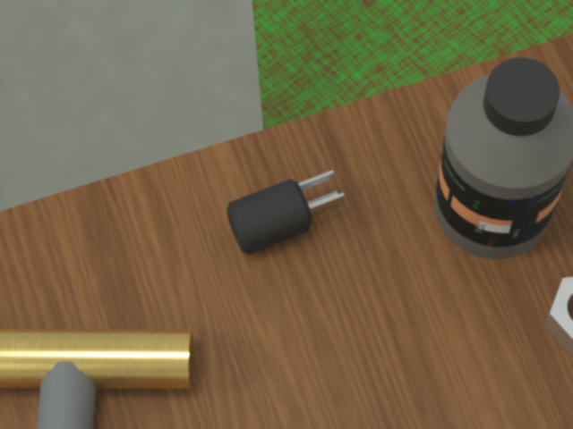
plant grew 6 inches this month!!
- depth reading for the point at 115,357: 24.9 inches.
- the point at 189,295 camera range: 26.5 inches.
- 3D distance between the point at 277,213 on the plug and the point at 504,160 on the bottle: 4.6 inches.
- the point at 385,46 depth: 65.5 inches.
